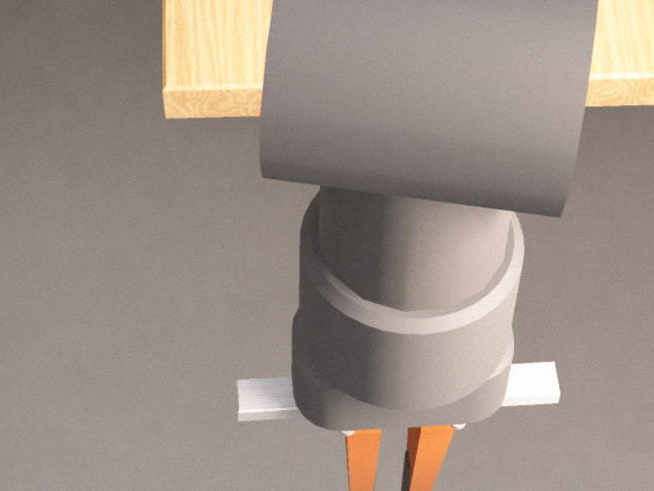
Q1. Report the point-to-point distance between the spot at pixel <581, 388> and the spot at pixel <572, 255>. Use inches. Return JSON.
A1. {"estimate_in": 5}

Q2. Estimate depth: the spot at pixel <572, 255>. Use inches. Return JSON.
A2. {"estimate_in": 61.7}

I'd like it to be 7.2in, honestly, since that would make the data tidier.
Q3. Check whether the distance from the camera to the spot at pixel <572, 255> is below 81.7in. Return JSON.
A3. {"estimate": true}

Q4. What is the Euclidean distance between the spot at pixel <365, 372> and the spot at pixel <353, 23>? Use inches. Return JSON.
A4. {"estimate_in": 4.9}

